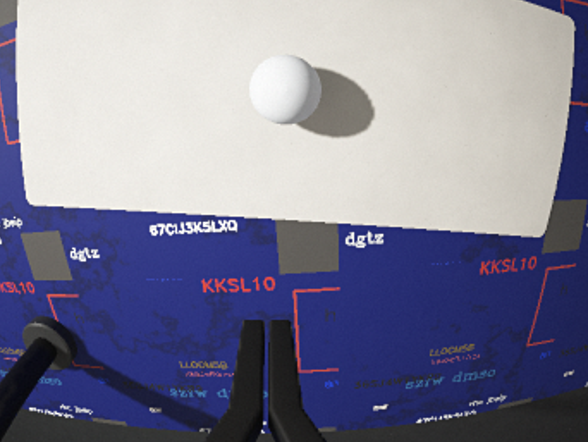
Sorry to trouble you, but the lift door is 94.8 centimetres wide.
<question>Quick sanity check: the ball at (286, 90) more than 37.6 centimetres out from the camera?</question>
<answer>No</answer>
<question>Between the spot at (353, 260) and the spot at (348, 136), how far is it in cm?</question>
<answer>About 14.3 centimetres</answer>
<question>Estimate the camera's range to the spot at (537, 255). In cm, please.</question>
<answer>About 45.1 centimetres</answer>
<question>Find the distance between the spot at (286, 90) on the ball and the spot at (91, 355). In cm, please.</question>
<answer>About 46.6 centimetres</answer>
